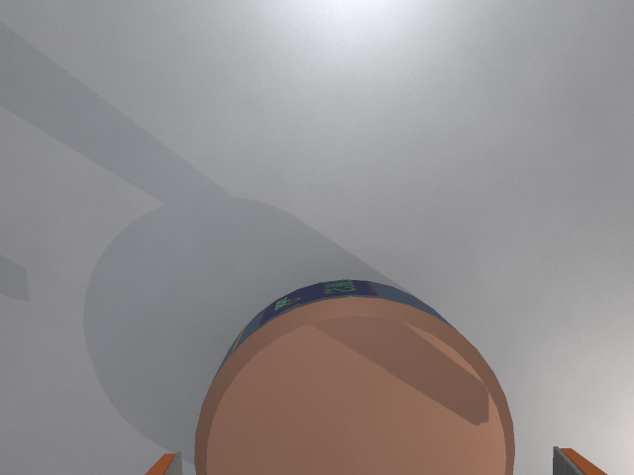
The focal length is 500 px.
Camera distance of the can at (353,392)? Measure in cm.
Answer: About 12.6 cm.
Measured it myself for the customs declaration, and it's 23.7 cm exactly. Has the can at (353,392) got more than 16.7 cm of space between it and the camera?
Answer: Yes.
